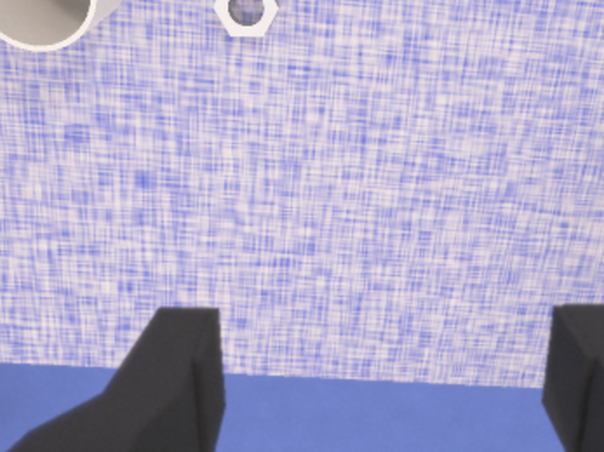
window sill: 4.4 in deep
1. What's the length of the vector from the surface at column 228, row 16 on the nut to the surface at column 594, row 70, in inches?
approximately 10.8 in
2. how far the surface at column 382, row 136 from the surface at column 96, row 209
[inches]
approximately 9 in
